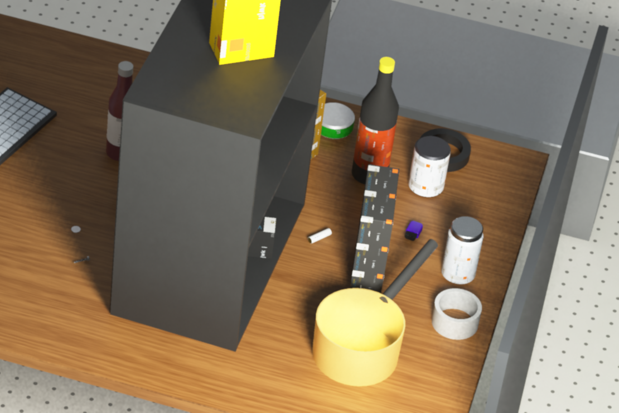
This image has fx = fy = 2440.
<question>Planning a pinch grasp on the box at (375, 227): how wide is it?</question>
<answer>6 cm</answer>
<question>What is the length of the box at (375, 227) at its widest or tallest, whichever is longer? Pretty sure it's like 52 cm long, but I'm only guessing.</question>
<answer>24 cm</answer>
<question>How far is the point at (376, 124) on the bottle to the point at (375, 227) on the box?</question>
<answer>34 cm</answer>
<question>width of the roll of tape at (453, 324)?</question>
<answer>9 cm</answer>
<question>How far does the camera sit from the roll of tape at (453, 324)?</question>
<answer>471 cm</answer>
